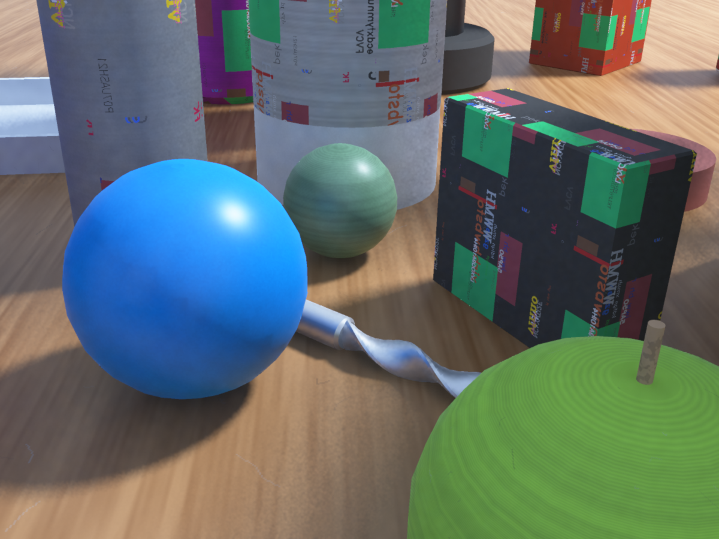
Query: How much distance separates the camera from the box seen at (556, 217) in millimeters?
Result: 225
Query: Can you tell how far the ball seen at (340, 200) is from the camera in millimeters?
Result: 280
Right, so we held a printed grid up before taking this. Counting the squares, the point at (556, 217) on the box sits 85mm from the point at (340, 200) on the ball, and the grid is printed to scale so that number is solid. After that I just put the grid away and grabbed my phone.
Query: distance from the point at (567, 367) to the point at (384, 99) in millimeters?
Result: 220
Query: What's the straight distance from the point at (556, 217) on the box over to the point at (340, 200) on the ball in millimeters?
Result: 85
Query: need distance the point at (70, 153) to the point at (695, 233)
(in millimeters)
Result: 256
